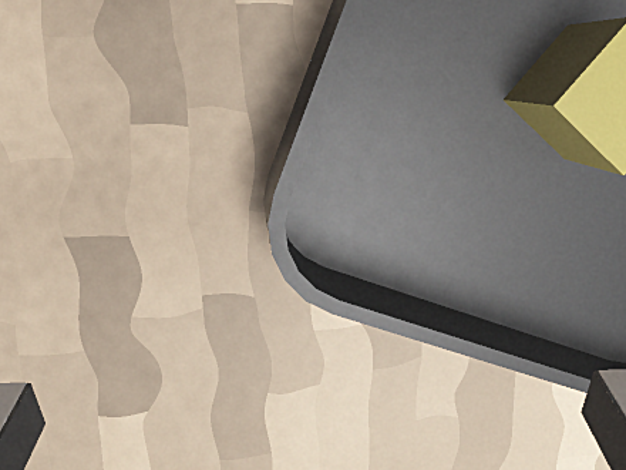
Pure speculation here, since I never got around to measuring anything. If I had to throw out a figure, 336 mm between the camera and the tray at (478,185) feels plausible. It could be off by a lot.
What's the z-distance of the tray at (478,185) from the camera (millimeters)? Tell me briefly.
The depth is 279 mm.
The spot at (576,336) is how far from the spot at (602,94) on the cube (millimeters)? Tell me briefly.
I get 143 mm.
